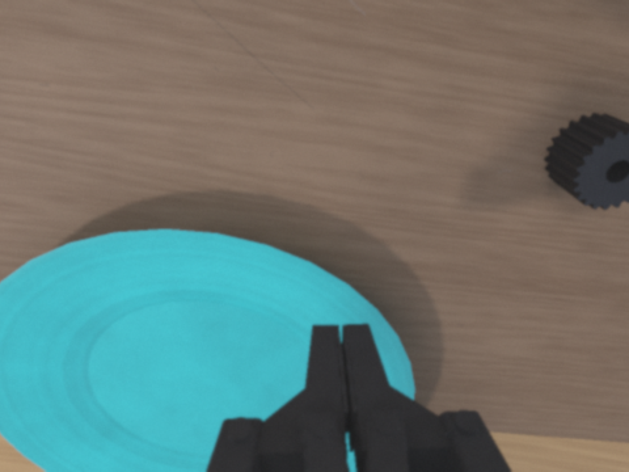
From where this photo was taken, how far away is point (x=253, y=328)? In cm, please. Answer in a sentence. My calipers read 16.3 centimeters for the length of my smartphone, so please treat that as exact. The z-distance from the camera to point (x=253, y=328) is 16.9 centimeters.
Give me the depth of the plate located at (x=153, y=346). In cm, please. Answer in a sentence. The plate located at (x=153, y=346) has a depth from the camera of 17.4 centimeters.
